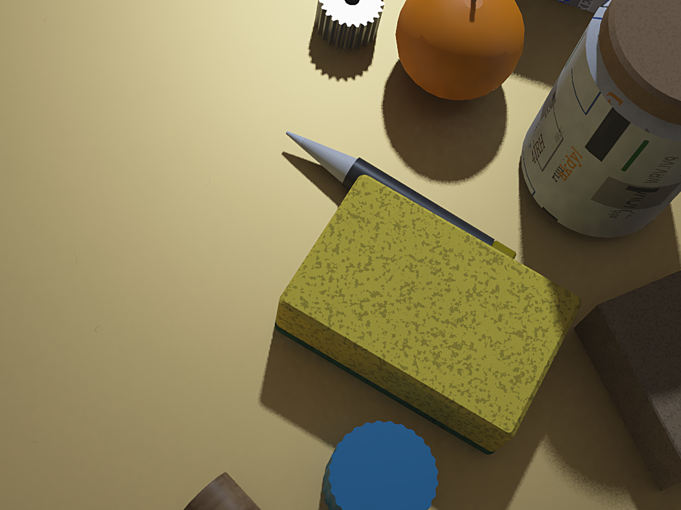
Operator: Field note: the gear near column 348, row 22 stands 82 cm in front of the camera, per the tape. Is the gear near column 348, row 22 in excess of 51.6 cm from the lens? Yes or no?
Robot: yes
